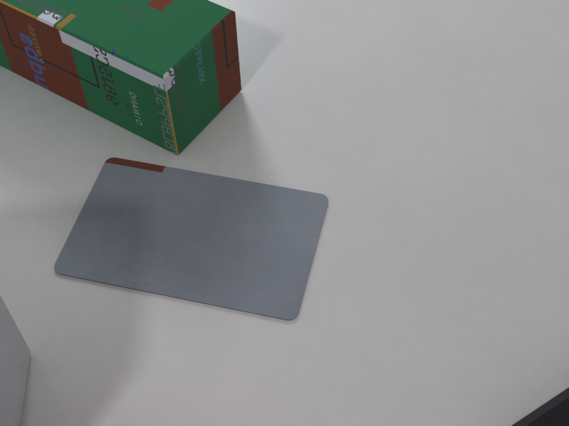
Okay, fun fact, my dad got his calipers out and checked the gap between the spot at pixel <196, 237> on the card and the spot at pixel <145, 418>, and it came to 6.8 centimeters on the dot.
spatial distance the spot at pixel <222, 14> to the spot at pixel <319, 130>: 5.8 centimeters.
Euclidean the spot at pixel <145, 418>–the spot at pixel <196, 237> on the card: 6.8 centimeters.
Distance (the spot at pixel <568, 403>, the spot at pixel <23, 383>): 16.5 centimeters.
